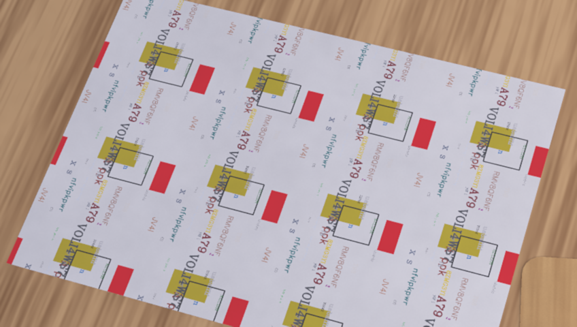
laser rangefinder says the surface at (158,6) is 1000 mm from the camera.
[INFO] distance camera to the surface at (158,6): 1000 mm
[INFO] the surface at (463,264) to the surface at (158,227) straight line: 187 mm
